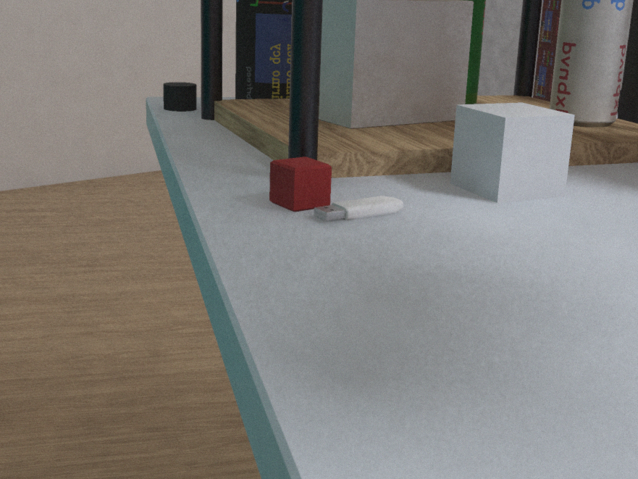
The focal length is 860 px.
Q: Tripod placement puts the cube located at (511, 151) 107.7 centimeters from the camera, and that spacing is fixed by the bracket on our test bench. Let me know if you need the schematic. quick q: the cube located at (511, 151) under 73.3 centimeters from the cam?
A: No.
